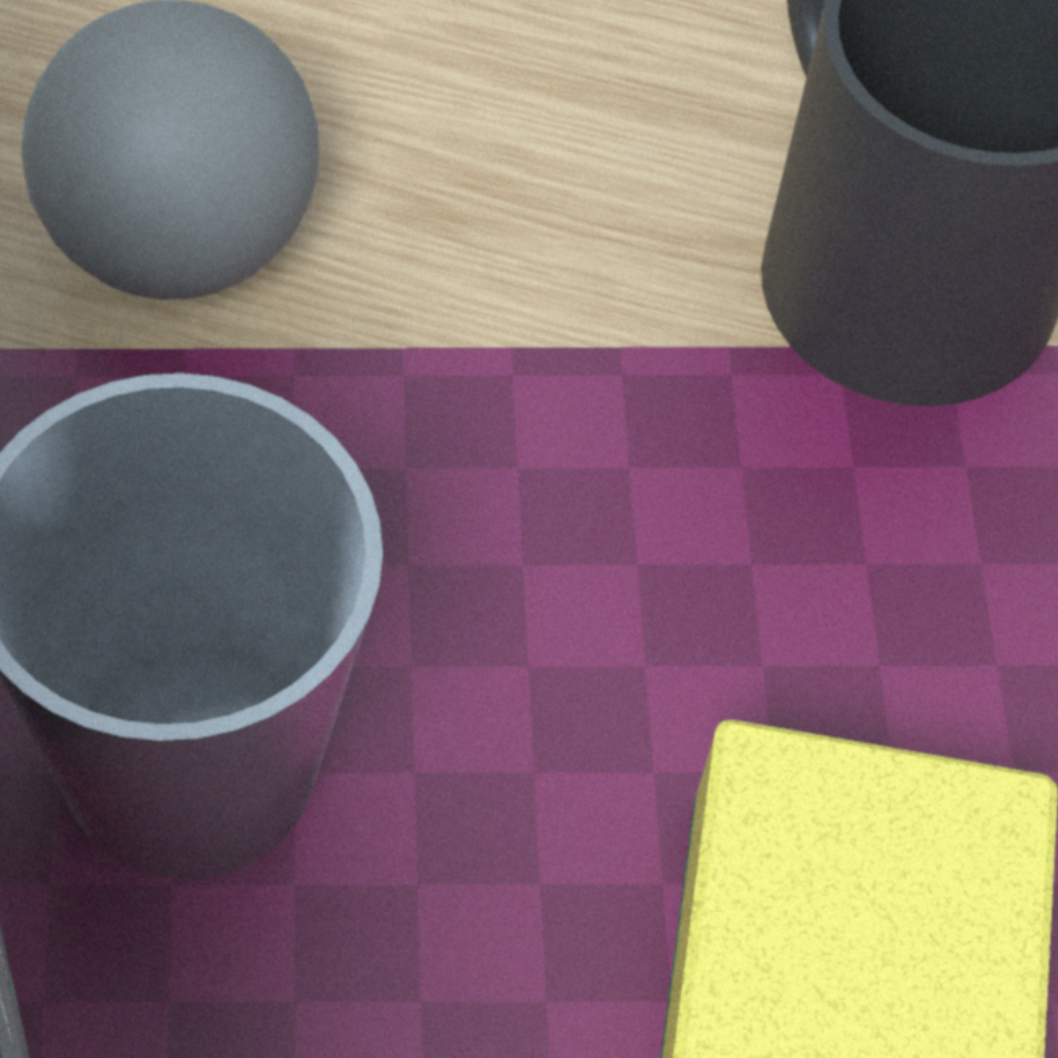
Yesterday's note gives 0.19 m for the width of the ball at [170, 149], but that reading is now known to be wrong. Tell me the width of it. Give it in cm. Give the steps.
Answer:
Distance ≈ 57.4 cm
Opposite edges: (22, 149), (318, 149)
Span in the image = 318 - 22 = 296 px
Focal length ≈ 2620 px
Actual span = distance * span in the image / focal length = 57.4 * 296 / 2620 = 6.5 cm
